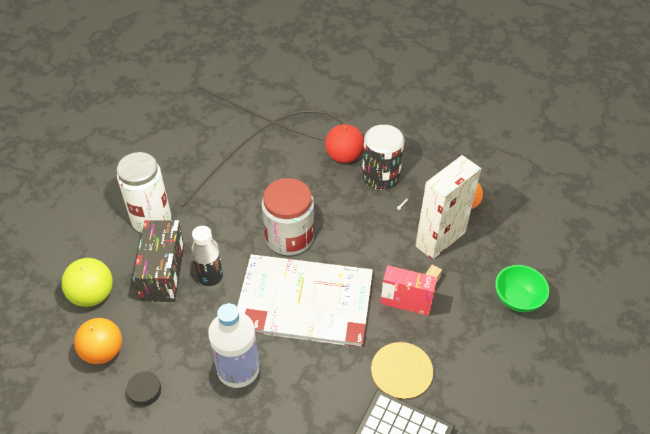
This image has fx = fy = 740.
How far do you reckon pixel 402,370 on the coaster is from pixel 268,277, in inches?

11.1 inches

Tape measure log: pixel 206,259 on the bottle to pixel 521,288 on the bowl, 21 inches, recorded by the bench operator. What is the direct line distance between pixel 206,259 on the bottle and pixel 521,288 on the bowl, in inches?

21 inches

